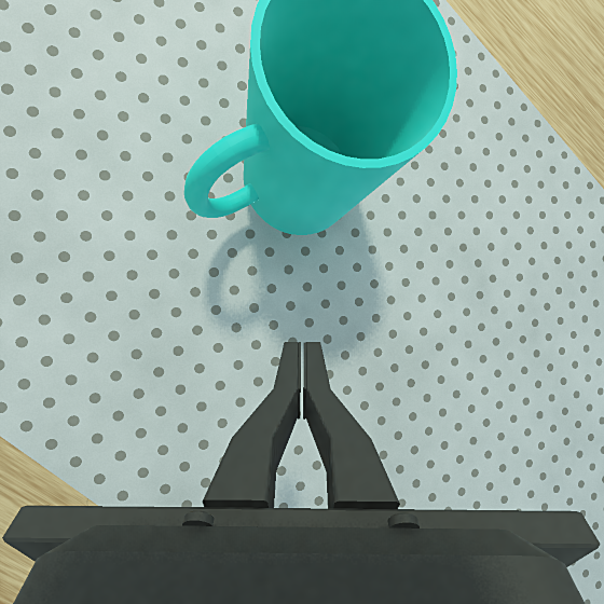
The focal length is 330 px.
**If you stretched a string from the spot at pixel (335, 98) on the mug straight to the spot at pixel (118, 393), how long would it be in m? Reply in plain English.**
Going straight from the spot at pixel (335, 98) on the mug to the spot at pixel (118, 393) covers 0.212 meters.

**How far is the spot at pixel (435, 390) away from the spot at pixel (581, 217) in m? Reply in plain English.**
As the crow flies, the spot at pixel (435, 390) to the spot at pixel (581, 217) is 0.188 meters.

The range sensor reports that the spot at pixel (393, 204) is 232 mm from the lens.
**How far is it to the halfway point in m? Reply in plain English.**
It works out to 0.116 meters.

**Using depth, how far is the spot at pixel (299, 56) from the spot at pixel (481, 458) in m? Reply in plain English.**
The straight-line distance between the spot at pixel (299, 56) and the spot at pixel (481, 458) is 0.284 meters.

